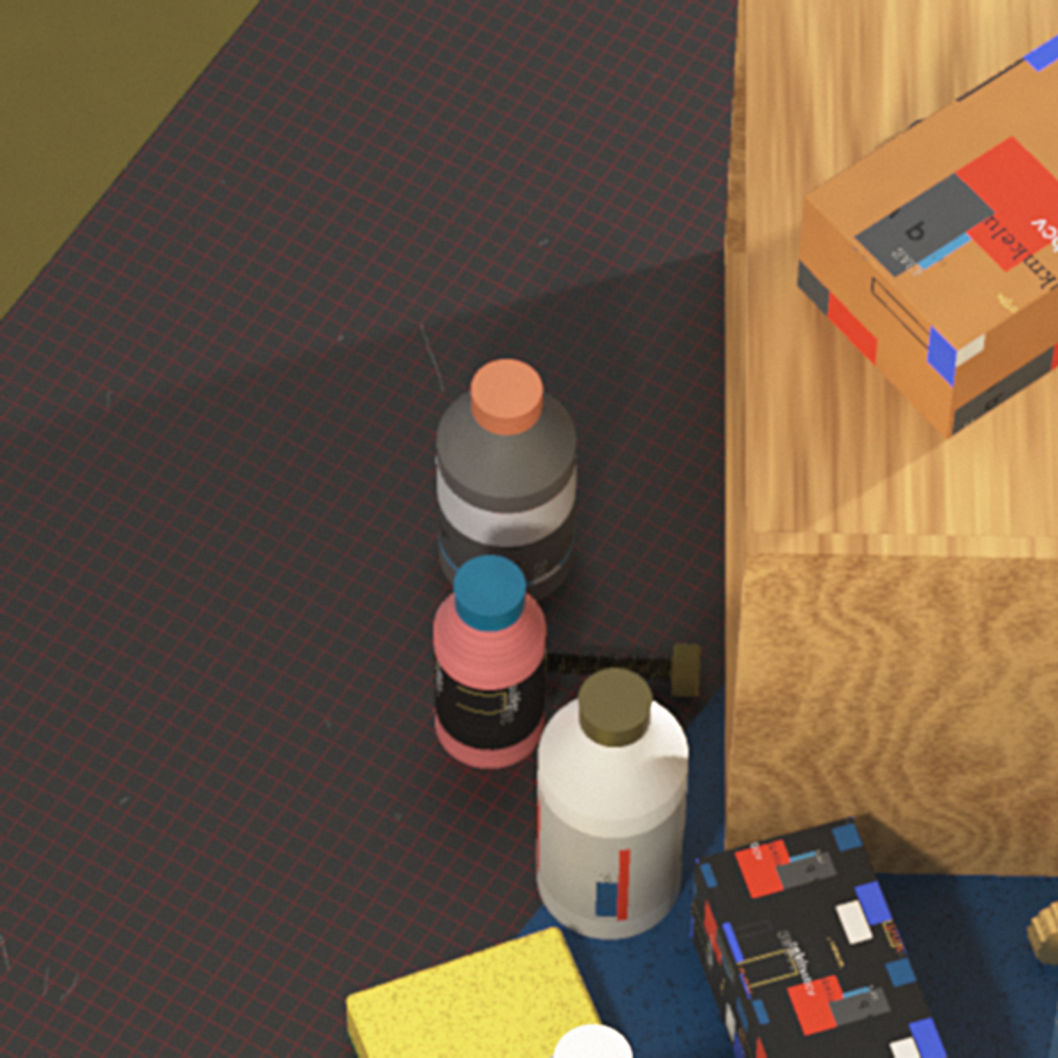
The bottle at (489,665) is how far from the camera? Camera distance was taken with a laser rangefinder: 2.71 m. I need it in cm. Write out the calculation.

Depth ≈ 271.0 cm (from the question)
No estimate is needed, so the answer is 271.0 cm.
